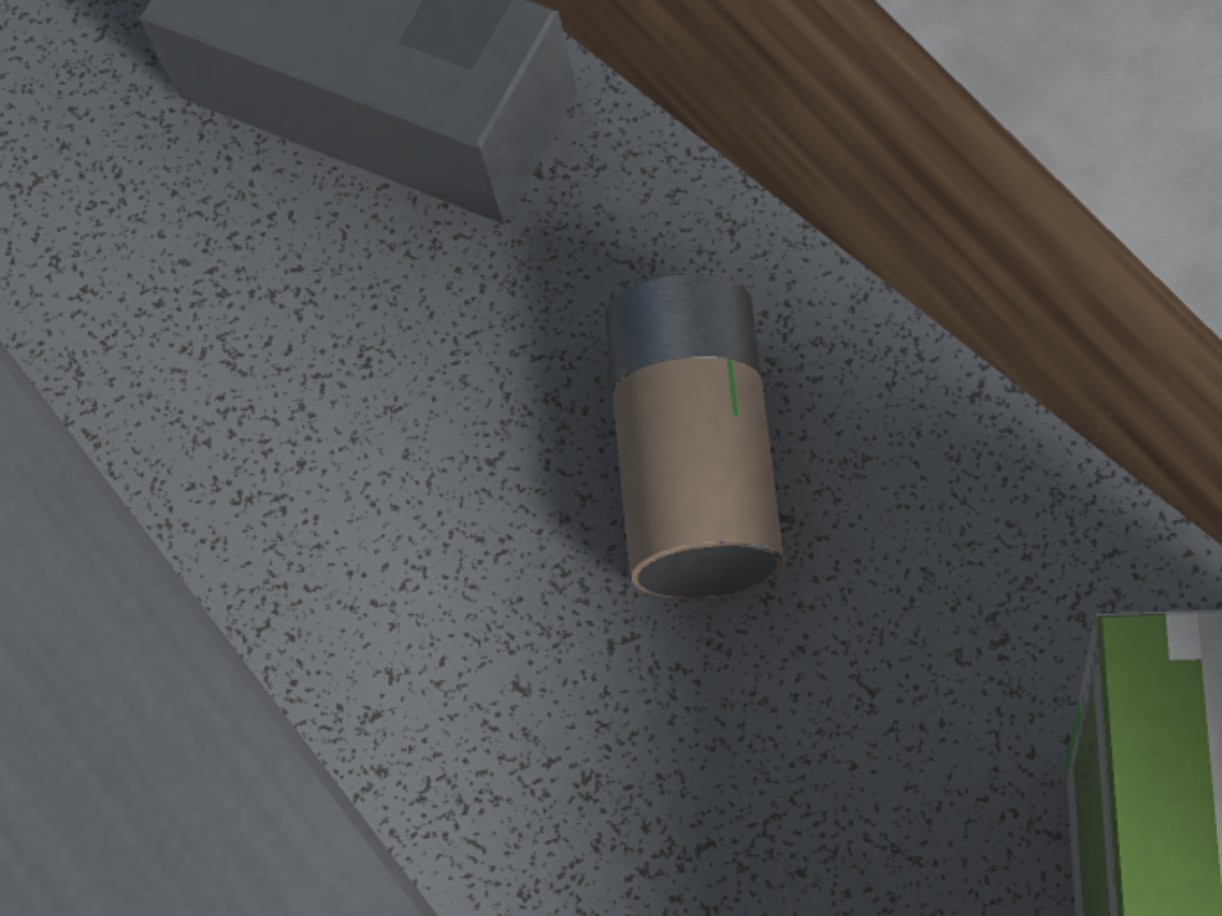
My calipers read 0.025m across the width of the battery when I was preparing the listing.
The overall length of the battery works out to 0.054m.
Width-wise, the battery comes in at 0.025m.
